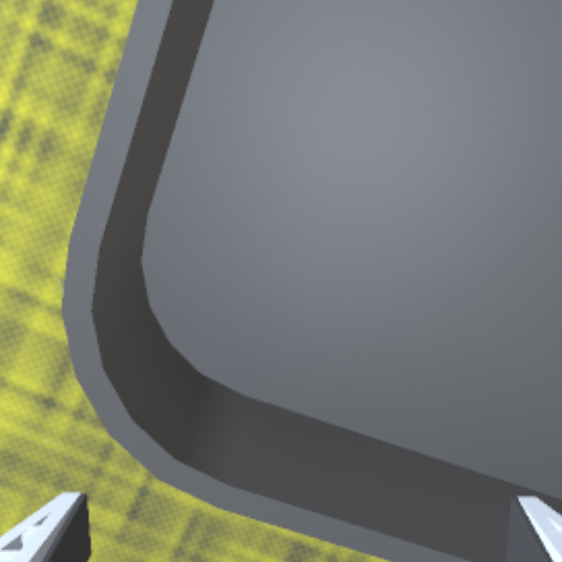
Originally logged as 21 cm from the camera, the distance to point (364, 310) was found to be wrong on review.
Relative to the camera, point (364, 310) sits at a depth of 19.5 cm.
